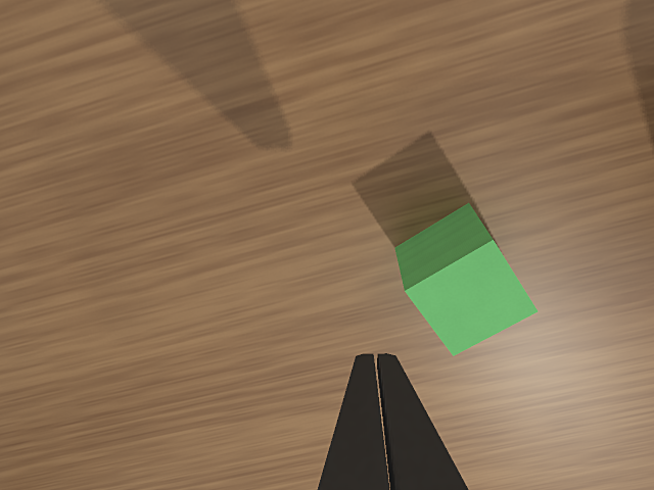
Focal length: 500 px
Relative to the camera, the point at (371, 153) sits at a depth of 15.4 centimeters.
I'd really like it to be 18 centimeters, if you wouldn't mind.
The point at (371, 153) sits 15.4 centimeters from the camera.
